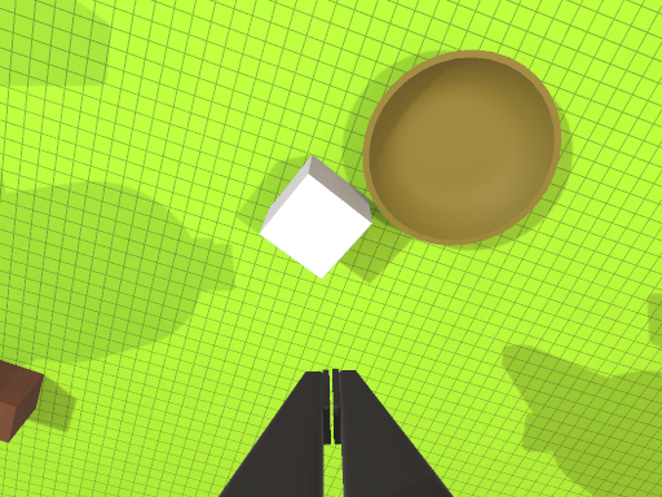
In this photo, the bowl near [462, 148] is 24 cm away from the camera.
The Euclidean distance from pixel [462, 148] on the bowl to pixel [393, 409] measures 16.3 cm.
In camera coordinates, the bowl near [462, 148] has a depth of 24 cm.
